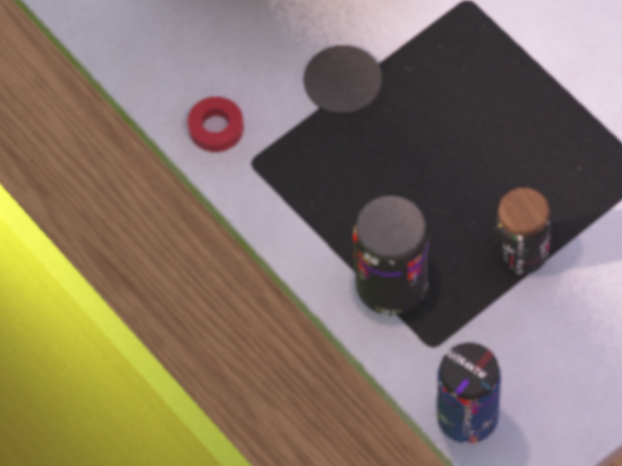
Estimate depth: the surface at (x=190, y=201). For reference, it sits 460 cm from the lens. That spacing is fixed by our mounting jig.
460 cm
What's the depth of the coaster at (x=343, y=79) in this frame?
about 382 cm
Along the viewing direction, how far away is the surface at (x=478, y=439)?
about 356 cm
